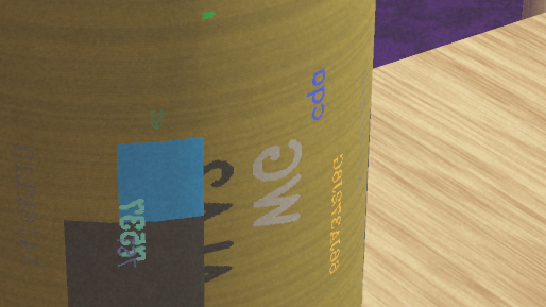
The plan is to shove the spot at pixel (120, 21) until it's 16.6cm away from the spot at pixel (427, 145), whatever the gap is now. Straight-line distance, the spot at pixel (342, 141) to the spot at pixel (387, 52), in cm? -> 224.1cm
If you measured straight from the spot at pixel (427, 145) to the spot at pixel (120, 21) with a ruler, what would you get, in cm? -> 19.5cm
